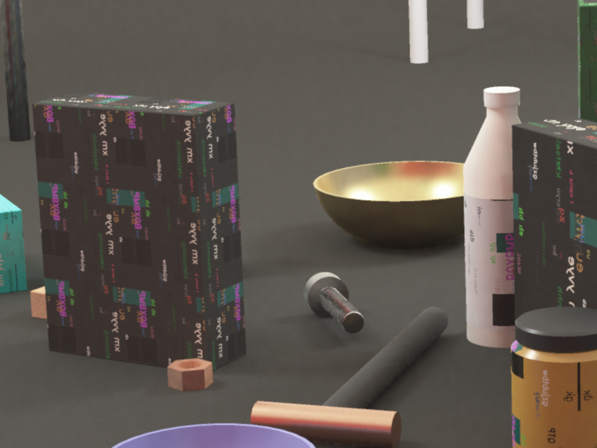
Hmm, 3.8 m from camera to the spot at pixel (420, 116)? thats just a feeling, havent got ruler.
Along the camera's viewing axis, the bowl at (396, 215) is 2.08 m out.
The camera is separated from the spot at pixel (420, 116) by 2.86 m.
